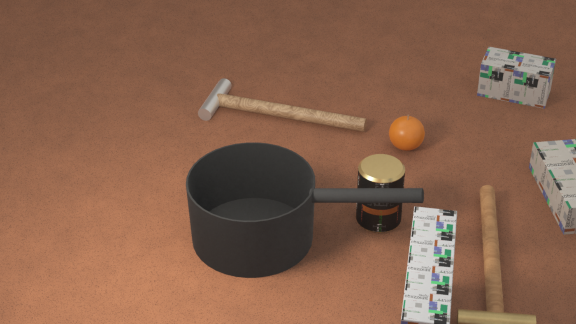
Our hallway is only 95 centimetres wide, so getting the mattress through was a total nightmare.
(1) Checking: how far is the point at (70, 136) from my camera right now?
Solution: It's roughly 187 centimetres from the lens.
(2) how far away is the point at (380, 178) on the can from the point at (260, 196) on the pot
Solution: ~23 centimetres
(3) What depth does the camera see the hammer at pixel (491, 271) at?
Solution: The hammer at pixel (491, 271) sits about 154 centimetres away.
